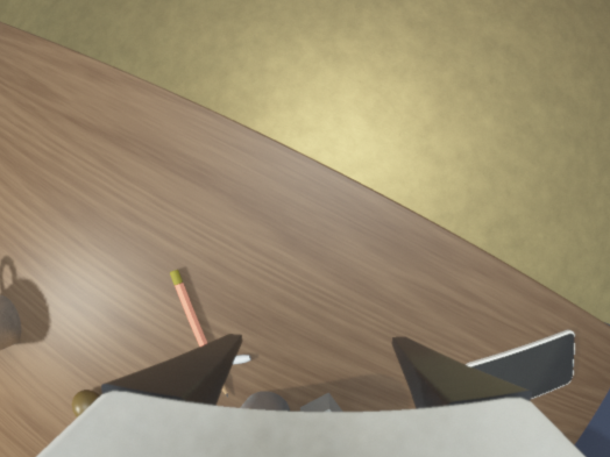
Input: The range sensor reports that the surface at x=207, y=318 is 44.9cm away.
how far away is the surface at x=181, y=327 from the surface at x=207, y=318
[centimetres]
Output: 4.2cm
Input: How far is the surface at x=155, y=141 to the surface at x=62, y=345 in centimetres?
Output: 35.7cm
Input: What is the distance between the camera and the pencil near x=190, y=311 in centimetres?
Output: 43.8cm.
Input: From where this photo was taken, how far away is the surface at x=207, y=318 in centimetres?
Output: Depth: 44.9cm.
